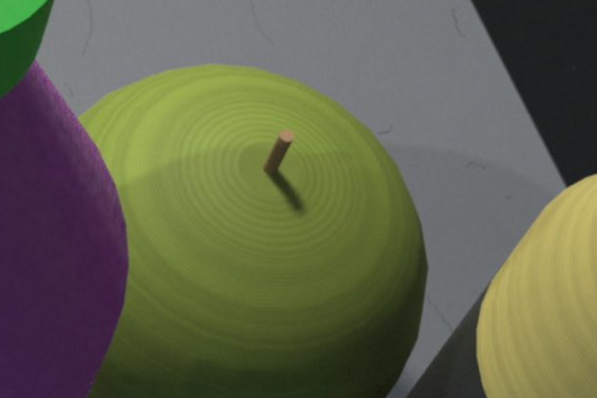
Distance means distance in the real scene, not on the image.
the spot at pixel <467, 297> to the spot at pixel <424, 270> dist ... 6.5 centimeters.
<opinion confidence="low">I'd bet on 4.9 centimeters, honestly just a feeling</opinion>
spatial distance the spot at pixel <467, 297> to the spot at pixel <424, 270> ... 6.5 centimeters.
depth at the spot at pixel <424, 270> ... 37.3 centimeters.
